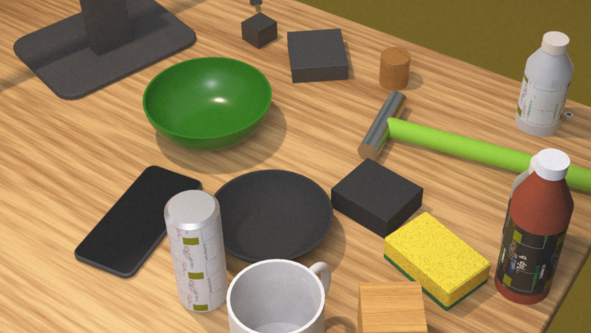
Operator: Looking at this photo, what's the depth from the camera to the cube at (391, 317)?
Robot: 836 millimeters
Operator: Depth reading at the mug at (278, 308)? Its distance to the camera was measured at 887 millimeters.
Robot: 887 millimeters
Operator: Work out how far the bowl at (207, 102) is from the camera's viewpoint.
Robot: 1157 millimeters
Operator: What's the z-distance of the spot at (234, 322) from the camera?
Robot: 791 millimeters
